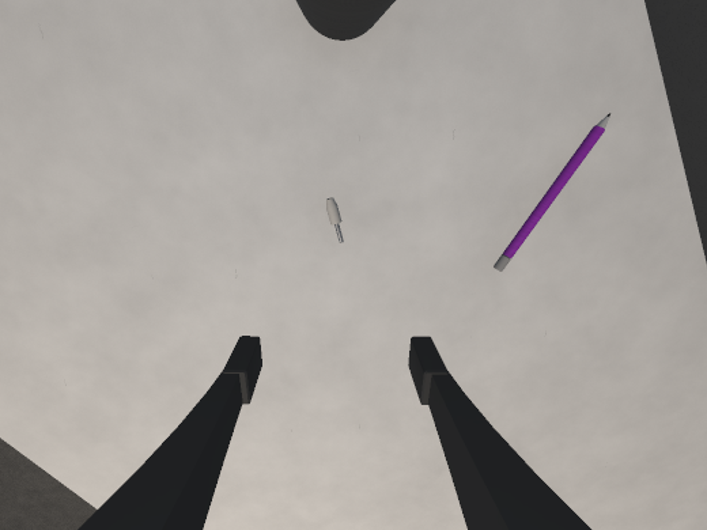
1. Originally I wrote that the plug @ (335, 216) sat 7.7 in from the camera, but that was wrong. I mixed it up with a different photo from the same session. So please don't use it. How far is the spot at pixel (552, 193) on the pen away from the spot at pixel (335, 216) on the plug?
about 7.2 in
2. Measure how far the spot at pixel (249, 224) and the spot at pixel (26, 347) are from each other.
about 10.1 in
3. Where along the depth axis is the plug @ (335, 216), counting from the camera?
about 10.5 in
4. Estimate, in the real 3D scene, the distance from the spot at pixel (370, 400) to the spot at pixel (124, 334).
about 10.1 in
